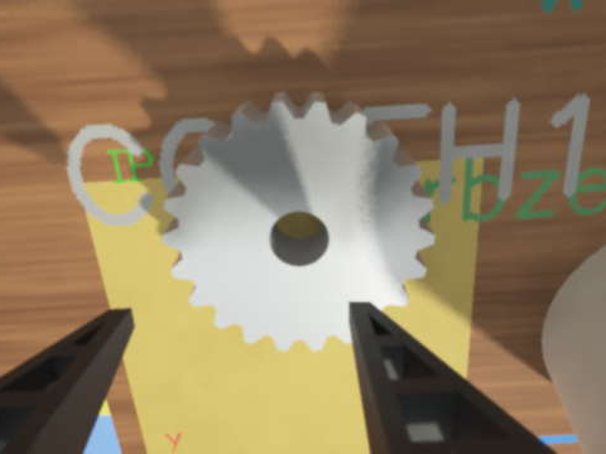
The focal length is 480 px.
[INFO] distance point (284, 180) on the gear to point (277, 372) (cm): 6.1
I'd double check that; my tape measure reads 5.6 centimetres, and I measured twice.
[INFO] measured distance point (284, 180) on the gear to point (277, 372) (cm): 5.6
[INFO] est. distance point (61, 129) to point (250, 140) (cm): 4.2
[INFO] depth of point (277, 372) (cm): 12.1
